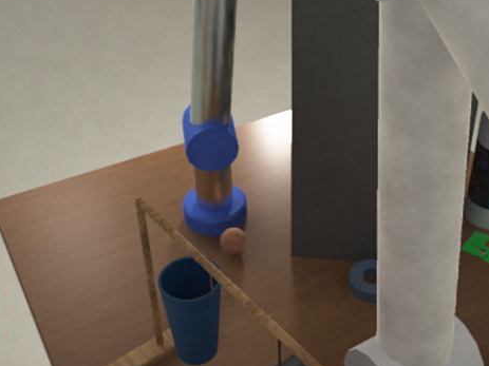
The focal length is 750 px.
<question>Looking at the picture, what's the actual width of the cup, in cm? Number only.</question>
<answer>5.7</answer>
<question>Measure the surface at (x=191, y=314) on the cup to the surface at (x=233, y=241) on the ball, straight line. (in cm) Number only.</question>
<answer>32.9</answer>
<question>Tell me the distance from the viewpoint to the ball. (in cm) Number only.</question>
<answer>111</answer>
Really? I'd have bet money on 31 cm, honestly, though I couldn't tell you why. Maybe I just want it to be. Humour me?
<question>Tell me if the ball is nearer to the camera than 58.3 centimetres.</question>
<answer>No</answer>
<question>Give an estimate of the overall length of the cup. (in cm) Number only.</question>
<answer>12.2</answer>
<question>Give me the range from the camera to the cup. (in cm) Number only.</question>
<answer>78.3</answer>
